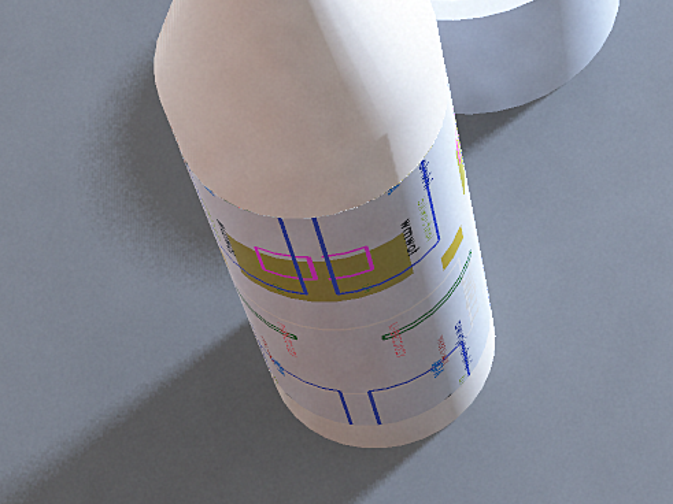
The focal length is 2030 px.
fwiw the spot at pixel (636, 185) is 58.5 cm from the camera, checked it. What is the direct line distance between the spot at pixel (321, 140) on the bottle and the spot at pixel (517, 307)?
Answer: 15.5 cm
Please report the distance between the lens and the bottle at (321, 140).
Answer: 43.1 cm
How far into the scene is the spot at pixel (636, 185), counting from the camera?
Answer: 58.5 cm
